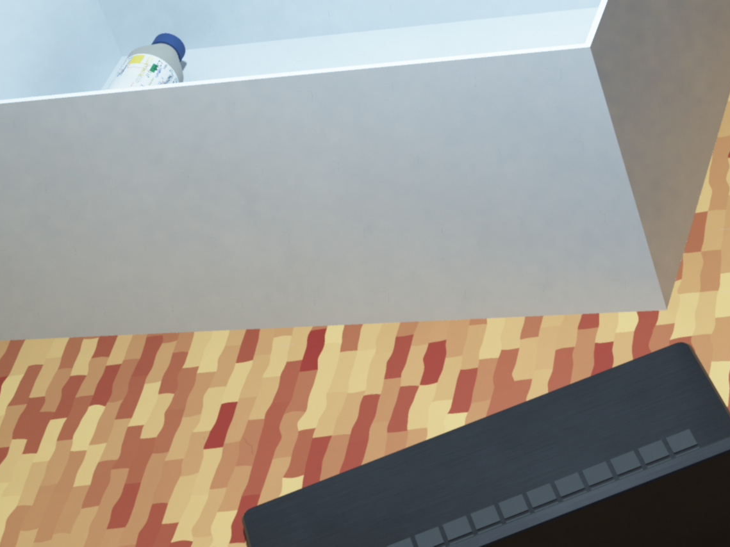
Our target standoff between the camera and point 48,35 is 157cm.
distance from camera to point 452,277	159cm
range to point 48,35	196cm
